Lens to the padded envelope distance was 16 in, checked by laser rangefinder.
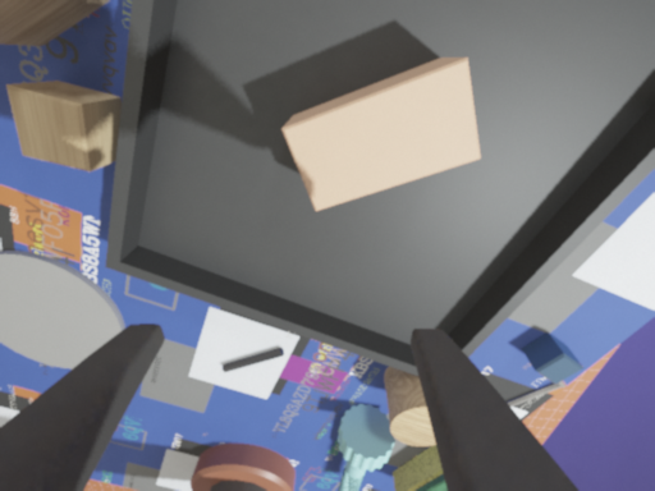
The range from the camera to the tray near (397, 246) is 6.6 in.
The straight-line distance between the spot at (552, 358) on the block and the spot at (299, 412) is 6.9 in.
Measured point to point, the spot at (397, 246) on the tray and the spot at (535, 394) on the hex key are 6.2 in apart.
